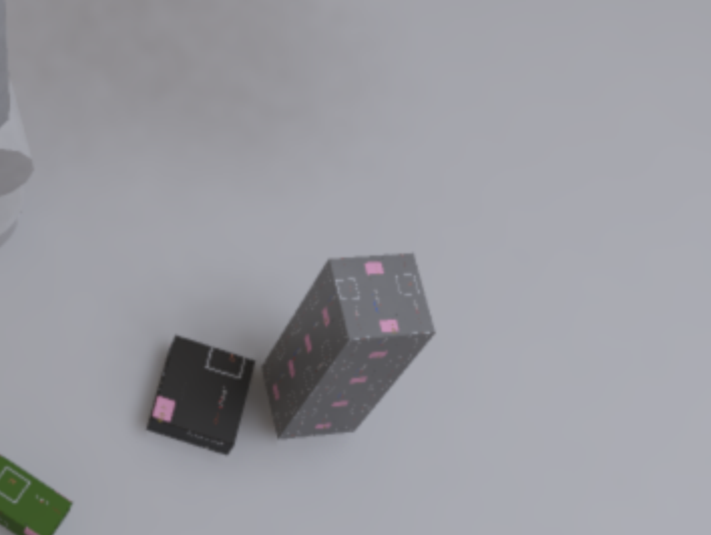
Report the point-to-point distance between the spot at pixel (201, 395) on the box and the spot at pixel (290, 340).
Measured in 3D, the distance from the spot at pixel (201, 395) on the box to the spot at pixel (290, 340) is 0.09 m.
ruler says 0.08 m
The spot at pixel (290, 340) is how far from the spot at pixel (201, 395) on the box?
Taking depth into account, the spot at pixel (201, 395) on the box and the spot at pixel (290, 340) are 0.08 m apart.
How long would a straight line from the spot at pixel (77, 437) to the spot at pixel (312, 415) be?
The direct distance between the spot at pixel (77, 437) and the spot at pixel (312, 415) works out to 0.17 m.
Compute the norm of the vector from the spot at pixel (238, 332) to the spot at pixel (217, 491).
Straight-line distance, the spot at pixel (238, 332) to the spot at pixel (217, 491): 0.13 m.
